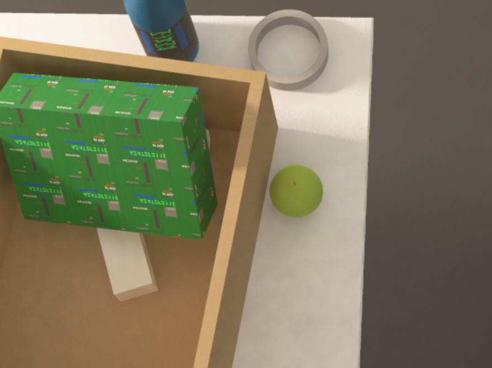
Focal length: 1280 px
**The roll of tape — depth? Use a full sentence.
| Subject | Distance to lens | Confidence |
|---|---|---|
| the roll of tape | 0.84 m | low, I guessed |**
The roll of tape has a depth from the camera of 1.51 m.

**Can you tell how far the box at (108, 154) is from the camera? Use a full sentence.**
Measured from the camera, the box at (108, 154) is 1.33 m away.

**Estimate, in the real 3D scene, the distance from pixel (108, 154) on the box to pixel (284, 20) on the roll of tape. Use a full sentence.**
The distance from pixel (108, 154) on the box to pixel (284, 20) on the roll of tape is 0.32 m.

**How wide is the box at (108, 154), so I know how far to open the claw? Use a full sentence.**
The box at (108, 154) measures 0.22 m across.

